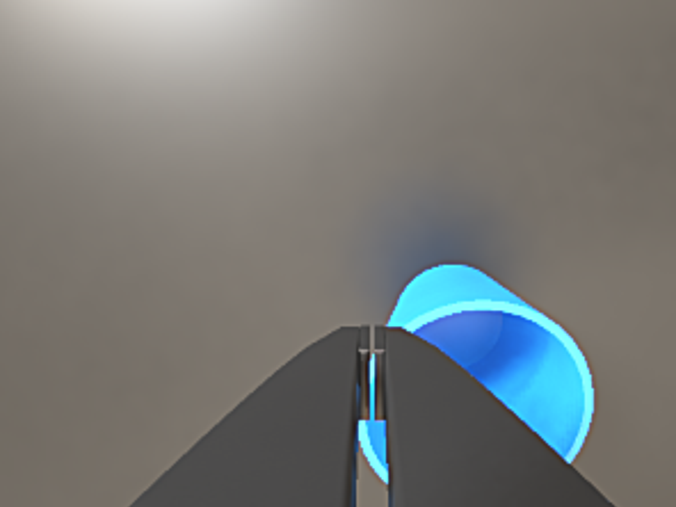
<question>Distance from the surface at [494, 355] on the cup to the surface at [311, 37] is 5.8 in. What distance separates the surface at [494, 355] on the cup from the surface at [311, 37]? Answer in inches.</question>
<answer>Straight line: 5.8 in.</answer>
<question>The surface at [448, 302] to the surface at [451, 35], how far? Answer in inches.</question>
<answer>4.7 in</answer>
